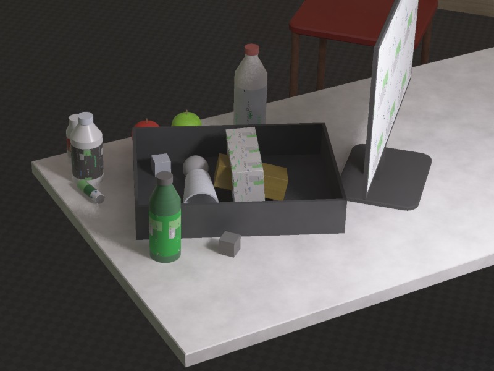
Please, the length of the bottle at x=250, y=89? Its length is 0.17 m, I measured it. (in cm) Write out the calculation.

Real size = 17.0 cm (from the question)
So the length is 17.0 cm.
